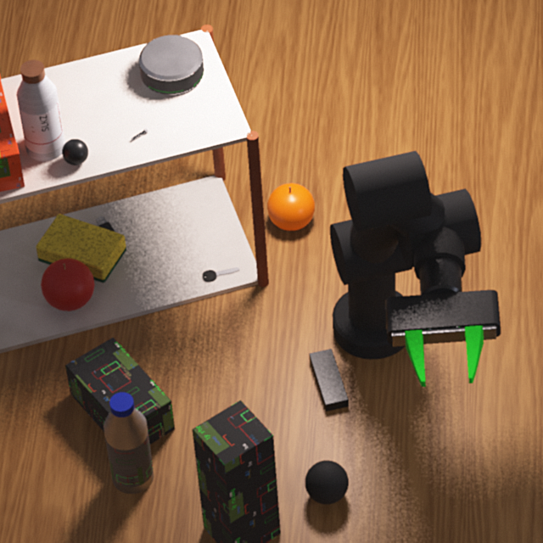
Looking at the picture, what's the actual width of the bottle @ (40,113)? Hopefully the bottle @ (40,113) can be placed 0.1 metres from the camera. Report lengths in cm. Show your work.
Distance from the camera ~ 302.1 cm
Edge pixels: (20, 113), (58, 107)
Span in the image = sqrt((58 - 20)**2 + (113 - 107)**2) = 38 px
Focal length ~ 2390 px
True span = distance from the camera * span in the image / focal length = 302.1 * 38 / 2390 = 4.8 cm
